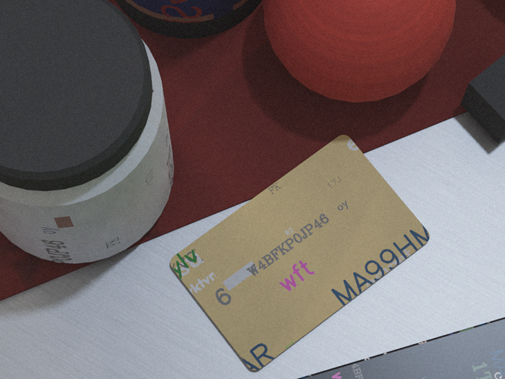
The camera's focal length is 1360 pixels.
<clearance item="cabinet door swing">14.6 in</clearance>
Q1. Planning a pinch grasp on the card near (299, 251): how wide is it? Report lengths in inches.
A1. Around 2.1 in

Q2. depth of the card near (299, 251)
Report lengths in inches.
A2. Around 20.2 in

